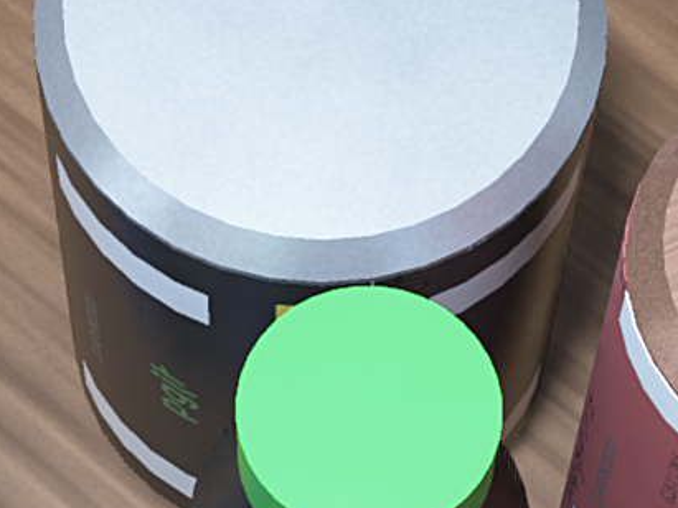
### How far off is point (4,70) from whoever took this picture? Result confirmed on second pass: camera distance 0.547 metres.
0.547 metres

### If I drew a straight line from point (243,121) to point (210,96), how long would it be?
Approximately 0.005 metres

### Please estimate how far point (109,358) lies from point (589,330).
Approximately 0.089 metres

